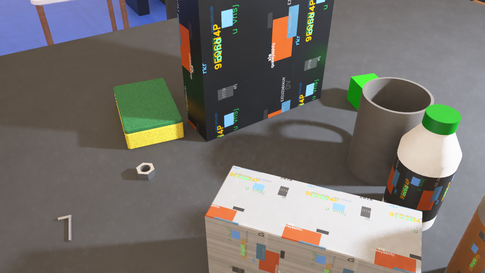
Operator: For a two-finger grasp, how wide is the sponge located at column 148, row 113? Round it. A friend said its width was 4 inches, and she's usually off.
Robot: I'd put it at 3 inches.
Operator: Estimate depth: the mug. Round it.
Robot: 17 inches, roughly.
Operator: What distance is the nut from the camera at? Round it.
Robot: I'd say 20 inches.
